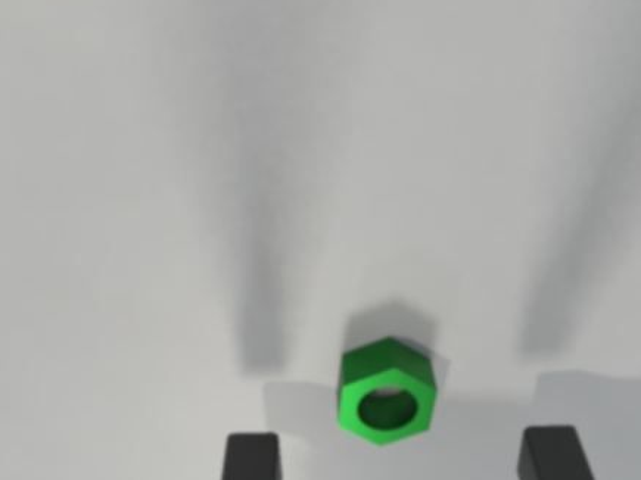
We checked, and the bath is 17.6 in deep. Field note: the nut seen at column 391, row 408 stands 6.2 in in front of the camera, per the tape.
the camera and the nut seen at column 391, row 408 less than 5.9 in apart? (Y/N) N.
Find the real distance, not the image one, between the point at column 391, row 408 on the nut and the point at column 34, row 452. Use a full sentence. The Euclidean distance from the point at column 391, row 408 on the nut to the point at column 34, row 452 measures 3.2 in.
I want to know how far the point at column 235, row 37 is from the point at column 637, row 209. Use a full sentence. The straight-line distance between the point at column 235, row 37 and the point at column 637, row 209 is 3.2 in.
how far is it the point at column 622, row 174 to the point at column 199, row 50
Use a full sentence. As the crow flies, the point at column 622, row 174 to the point at column 199, row 50 is 3.1 in.
